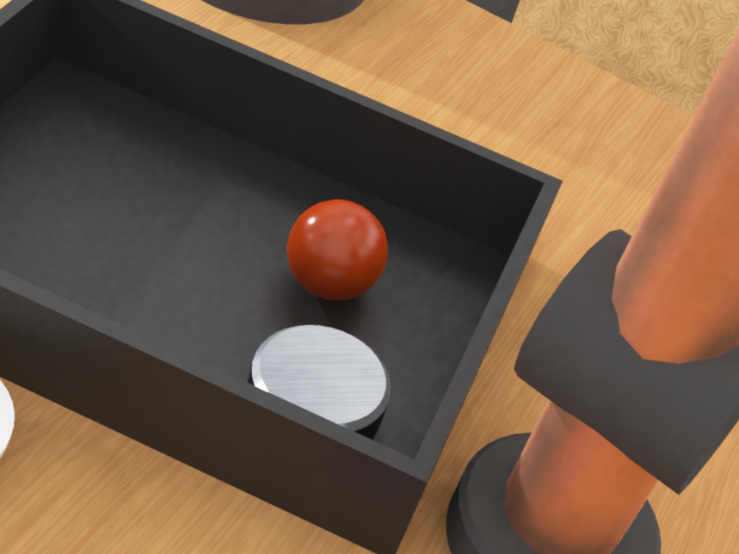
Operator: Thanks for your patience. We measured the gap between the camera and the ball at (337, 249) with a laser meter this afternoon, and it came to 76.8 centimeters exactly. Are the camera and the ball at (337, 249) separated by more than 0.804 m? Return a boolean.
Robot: false
